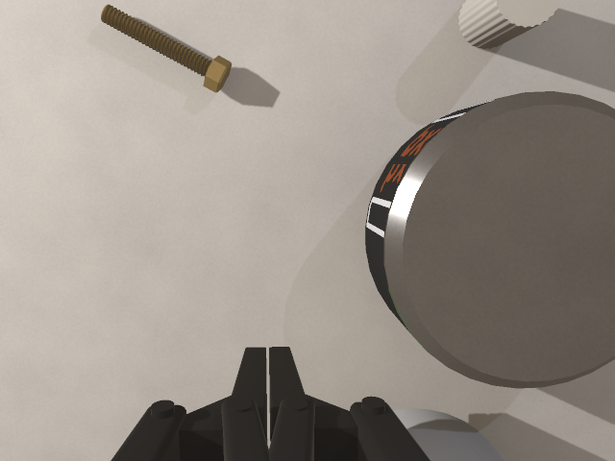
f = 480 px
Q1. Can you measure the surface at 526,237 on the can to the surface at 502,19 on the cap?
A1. Between the surface at 526,237 on the can and the surface at 502,19 on the cap, the distance is 61 mm.

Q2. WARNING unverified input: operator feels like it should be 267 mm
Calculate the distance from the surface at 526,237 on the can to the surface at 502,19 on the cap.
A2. Straight-line distance, the surface at 526,237 on the can to the surface at 502,19 on the cap: 61 mm.

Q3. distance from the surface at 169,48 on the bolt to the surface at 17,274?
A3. Taking depth into account, the surface at 169,48 on the bolt and the surface at 17,274 are 93 mm apart.

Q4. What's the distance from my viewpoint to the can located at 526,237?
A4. Seen from the camera, the can located at 526,237 lies at a depth of 136 mm.

